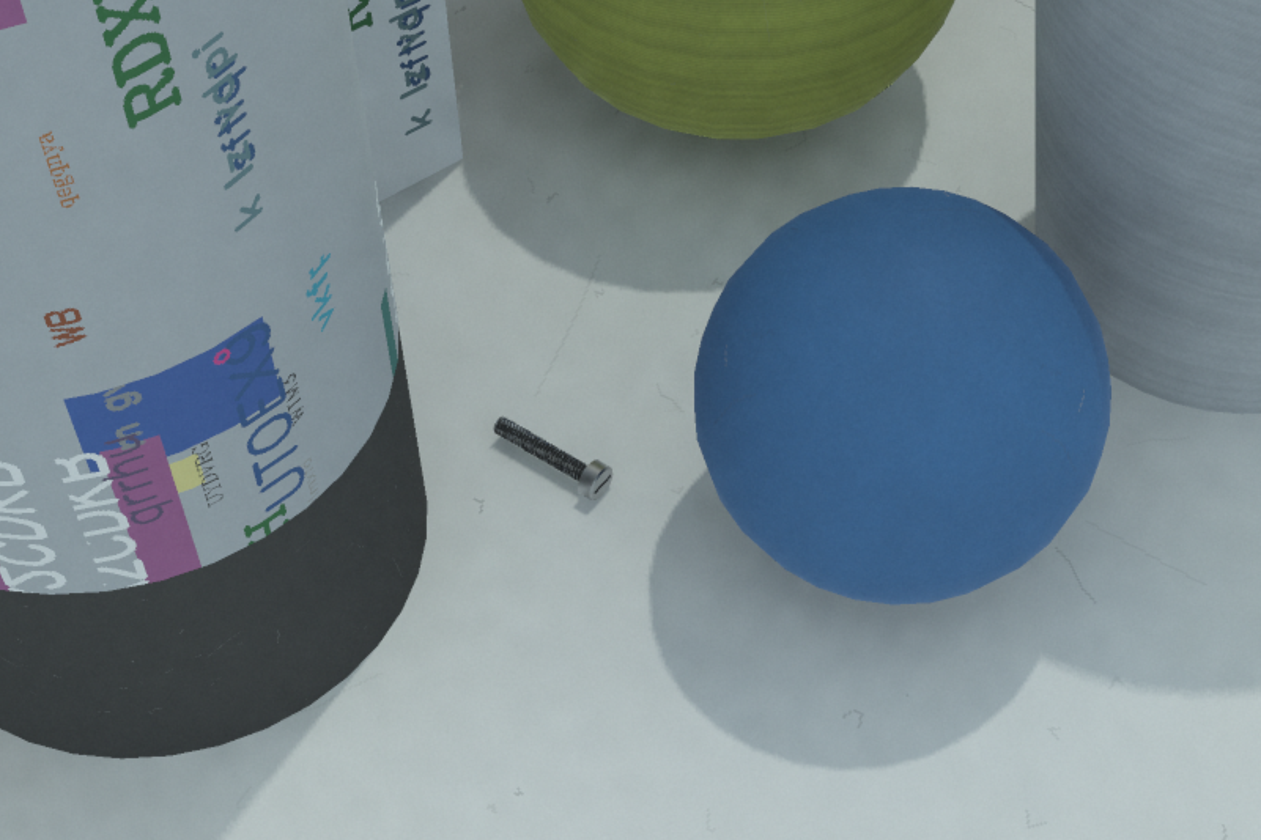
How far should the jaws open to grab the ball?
About 55mm.
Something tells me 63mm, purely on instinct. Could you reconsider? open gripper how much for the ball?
About 55mm.
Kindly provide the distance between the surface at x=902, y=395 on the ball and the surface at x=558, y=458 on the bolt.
About 70mm.
